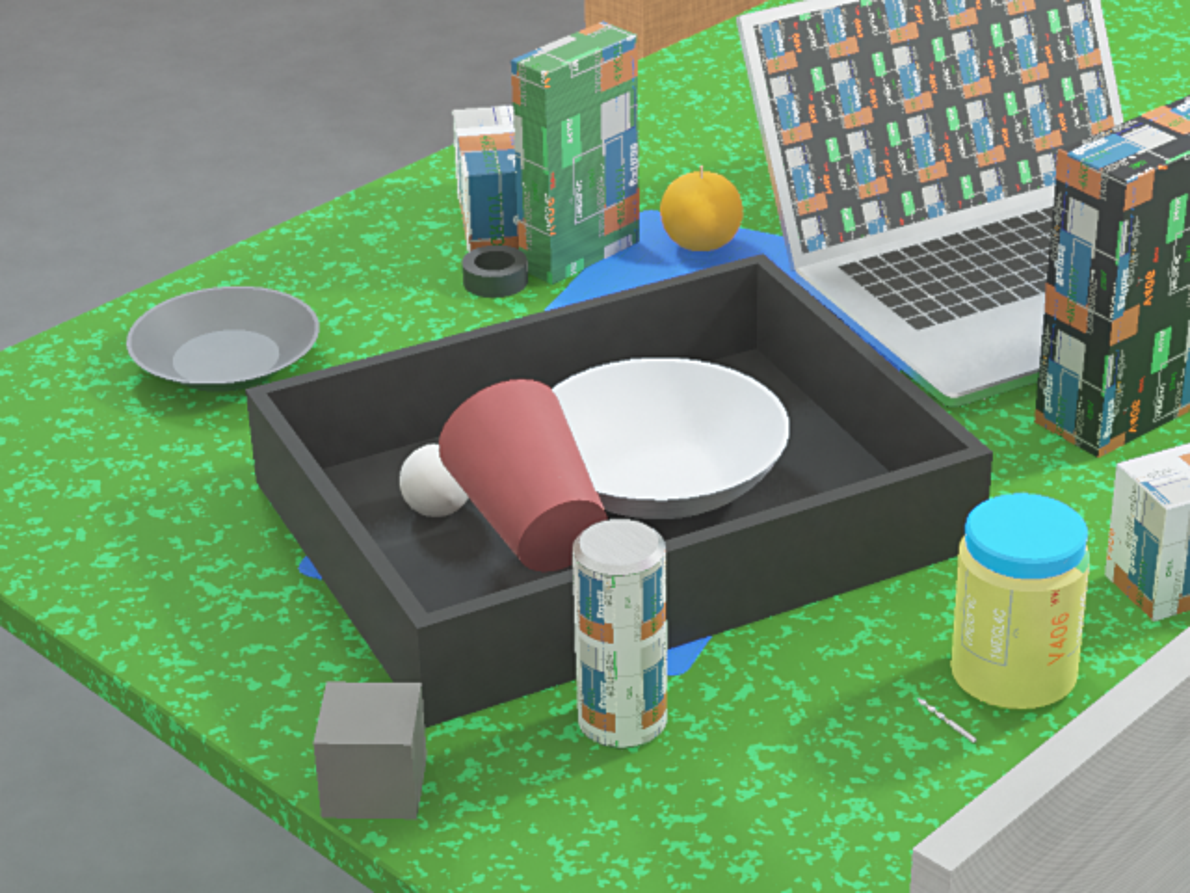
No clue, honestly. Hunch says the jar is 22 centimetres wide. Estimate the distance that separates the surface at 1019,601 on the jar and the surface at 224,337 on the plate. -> Taking depth into account, the surface at 1019,601 on the jar and the surface at 224,337 on the plate are 70 centimetres apart.
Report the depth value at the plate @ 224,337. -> The z-distance from the camera to the plate @ 224,337 is 189 centimetres.
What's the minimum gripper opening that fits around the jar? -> For the jar, the width is 7 centimetres.
